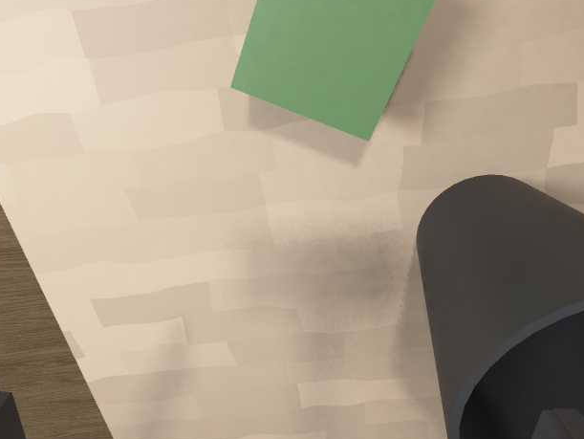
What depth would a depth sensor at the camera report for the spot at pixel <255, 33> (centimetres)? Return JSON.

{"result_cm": 14.3}

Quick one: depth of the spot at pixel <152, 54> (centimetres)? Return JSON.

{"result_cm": 19.5}

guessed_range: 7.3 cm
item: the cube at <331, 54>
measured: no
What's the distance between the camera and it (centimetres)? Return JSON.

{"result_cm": 14.4}

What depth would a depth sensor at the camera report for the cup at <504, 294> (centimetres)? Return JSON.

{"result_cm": 12.7}

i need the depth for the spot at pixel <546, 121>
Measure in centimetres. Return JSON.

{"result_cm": 20}

